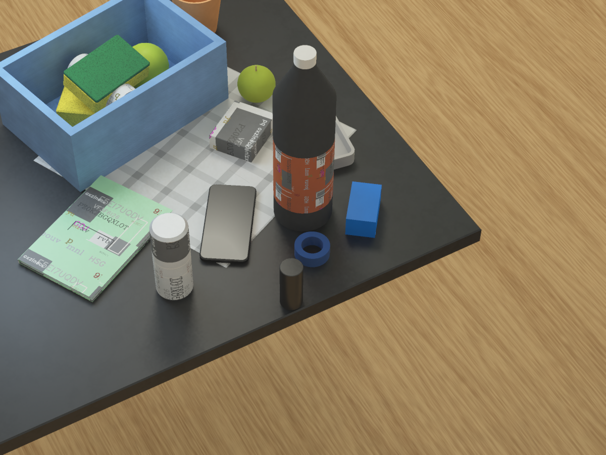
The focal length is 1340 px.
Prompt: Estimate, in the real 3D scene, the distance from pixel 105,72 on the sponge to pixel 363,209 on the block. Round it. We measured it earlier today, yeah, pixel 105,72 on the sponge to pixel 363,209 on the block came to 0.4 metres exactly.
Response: 0.4 metres

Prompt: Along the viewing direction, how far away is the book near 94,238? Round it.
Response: about 1.7 metres

